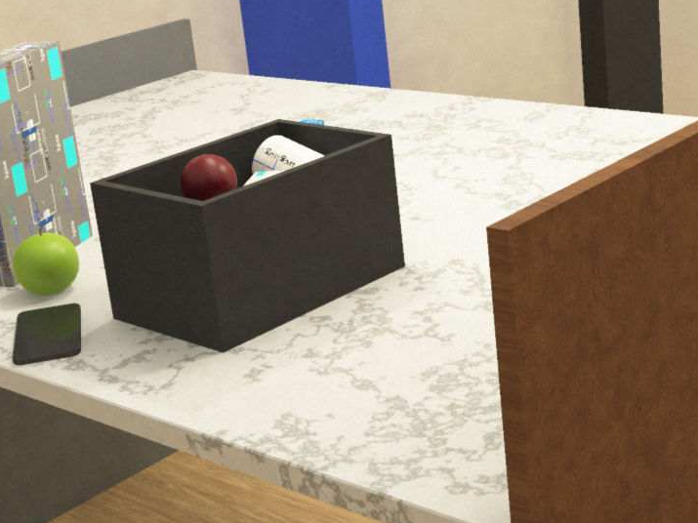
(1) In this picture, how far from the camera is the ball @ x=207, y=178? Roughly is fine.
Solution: 1.7 metres from the camera.
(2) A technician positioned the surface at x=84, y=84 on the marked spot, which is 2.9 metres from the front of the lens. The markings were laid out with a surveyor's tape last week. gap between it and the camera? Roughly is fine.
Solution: Depth: 2.9 metres.
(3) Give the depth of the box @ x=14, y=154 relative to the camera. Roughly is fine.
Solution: 1.9 metres from the camera.
